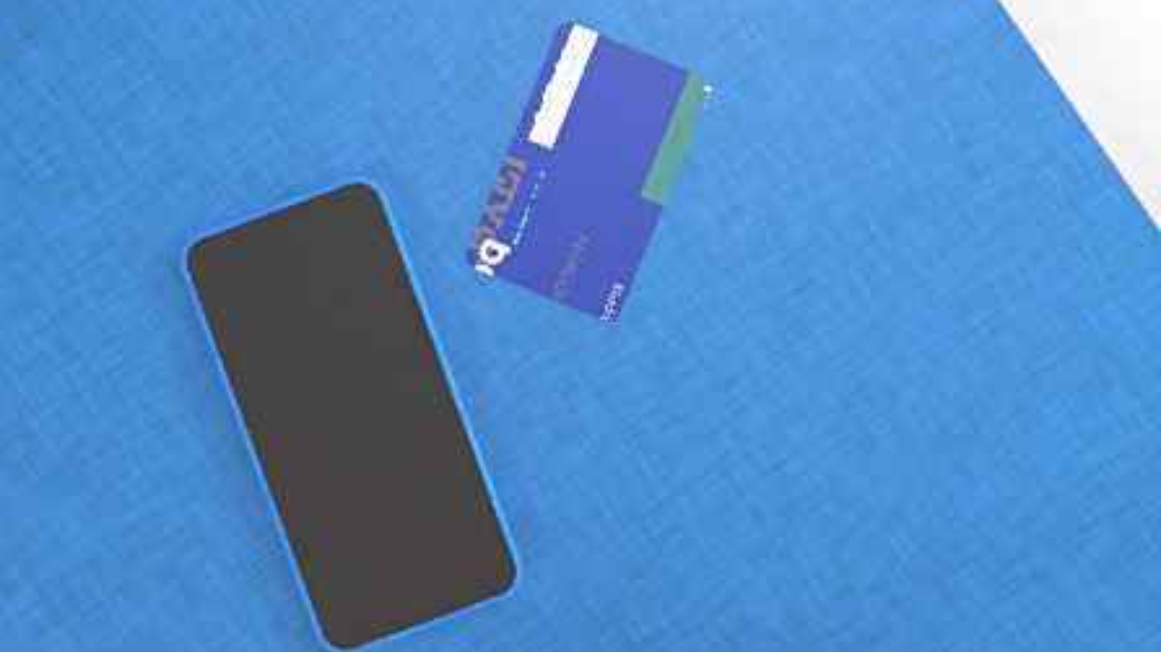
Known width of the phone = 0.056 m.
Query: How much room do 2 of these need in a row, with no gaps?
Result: That comes to 0.112 m.
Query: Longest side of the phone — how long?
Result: Along its longest axis, the phone measures 0.115 m.
